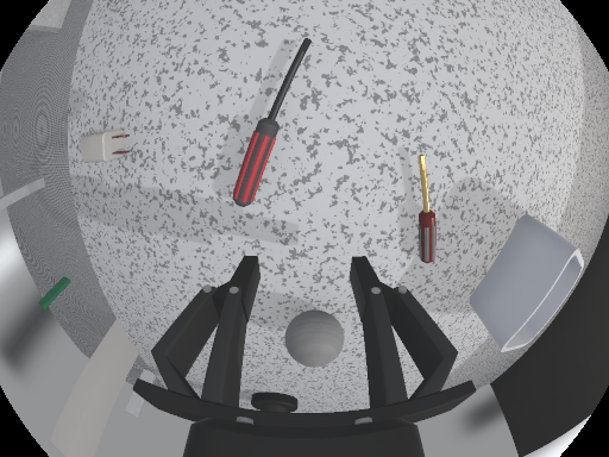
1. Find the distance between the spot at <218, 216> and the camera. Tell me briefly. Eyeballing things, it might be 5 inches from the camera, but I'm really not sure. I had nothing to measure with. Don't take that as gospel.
Close to 6 inches.
